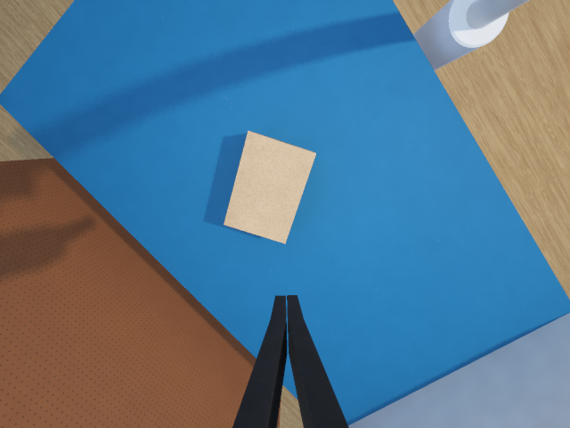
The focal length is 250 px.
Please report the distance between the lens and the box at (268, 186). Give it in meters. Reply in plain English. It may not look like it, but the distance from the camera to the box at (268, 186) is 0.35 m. The box at (268, 186) sits 0.35 m from the camera.
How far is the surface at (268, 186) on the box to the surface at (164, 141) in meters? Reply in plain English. Straight-line distance, the surface at (268, 186) on the box to the surface at (164, 141): 0.187 m.
